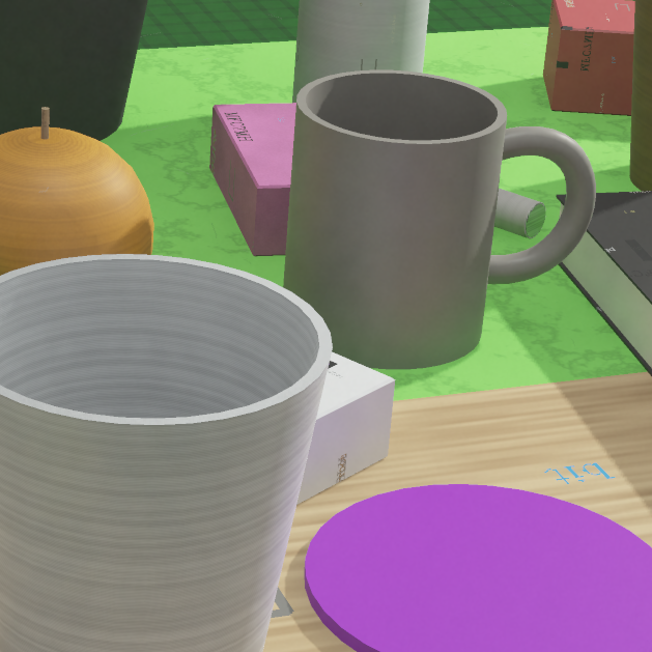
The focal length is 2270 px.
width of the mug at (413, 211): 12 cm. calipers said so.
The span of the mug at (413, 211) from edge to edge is 12 cm.
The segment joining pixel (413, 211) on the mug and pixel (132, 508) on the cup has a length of 29 cm.
